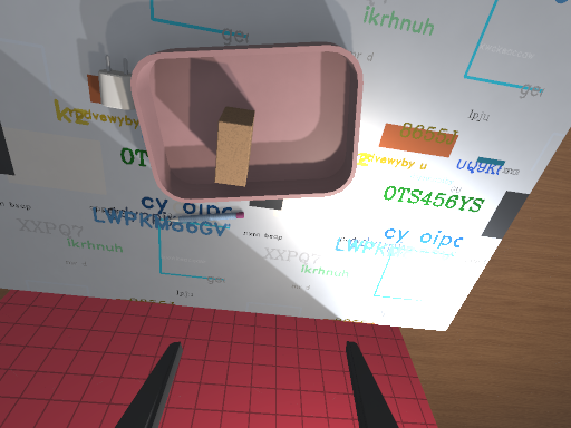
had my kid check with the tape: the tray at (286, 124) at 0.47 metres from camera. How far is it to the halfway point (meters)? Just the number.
0.235
